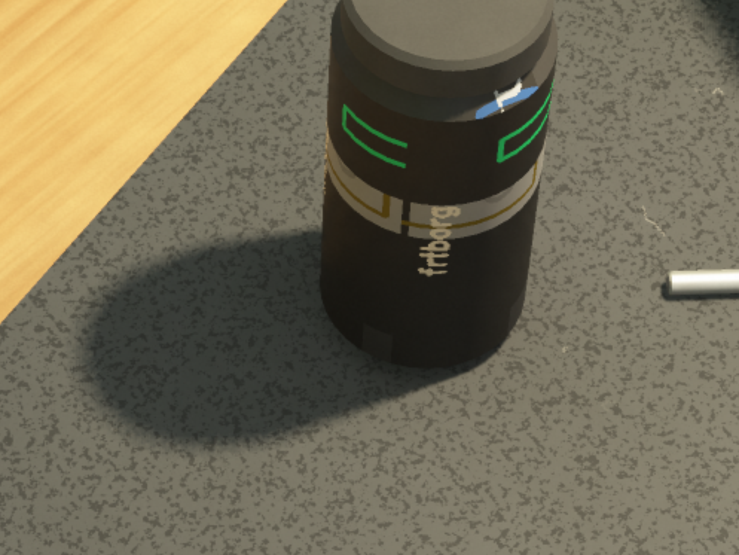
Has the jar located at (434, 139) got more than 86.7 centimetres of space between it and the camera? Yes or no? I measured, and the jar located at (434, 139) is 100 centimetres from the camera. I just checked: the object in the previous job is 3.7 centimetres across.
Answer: yes
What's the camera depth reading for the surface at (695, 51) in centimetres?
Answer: 121.1
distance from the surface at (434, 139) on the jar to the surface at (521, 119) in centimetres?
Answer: 3
